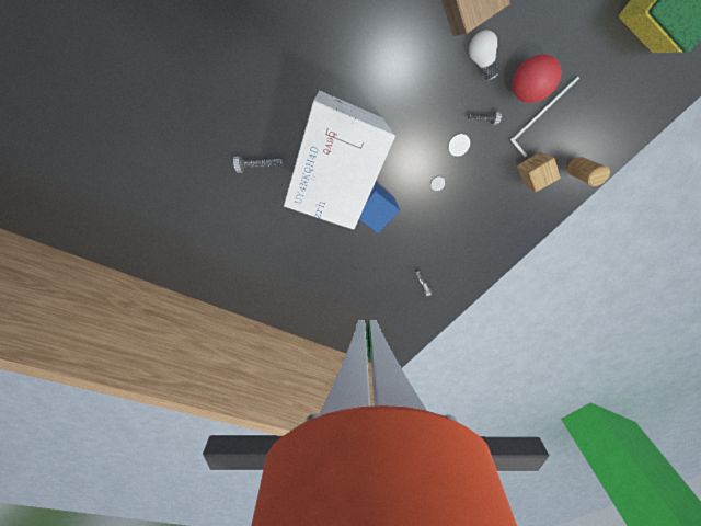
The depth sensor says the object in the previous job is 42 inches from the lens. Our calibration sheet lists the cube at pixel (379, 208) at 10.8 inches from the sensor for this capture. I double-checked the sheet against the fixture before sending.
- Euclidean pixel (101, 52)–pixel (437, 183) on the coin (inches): 11.6
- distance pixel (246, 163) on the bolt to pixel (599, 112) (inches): 12.5
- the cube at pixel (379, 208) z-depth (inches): 10.8
